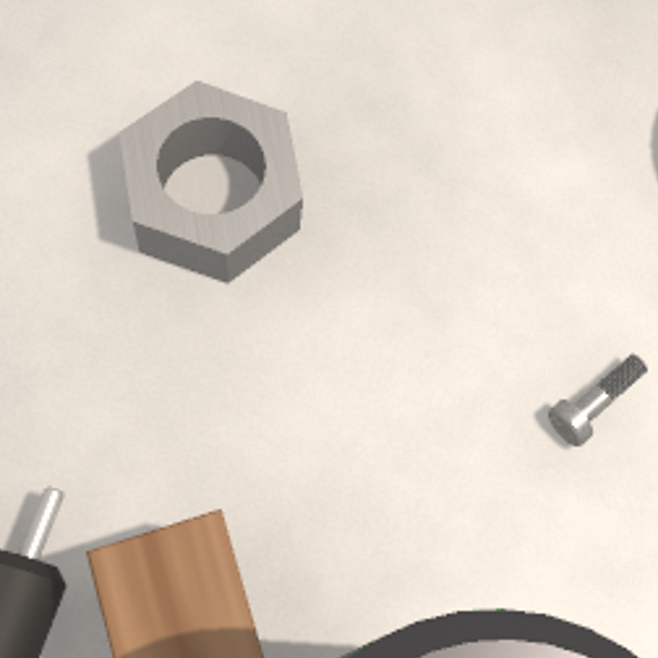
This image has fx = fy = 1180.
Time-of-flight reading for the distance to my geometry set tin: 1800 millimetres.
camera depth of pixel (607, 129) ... 308 millimetres
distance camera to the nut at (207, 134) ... 286 millimetres
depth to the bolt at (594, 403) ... 276 millimetres
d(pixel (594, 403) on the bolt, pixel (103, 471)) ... 114 millimetres
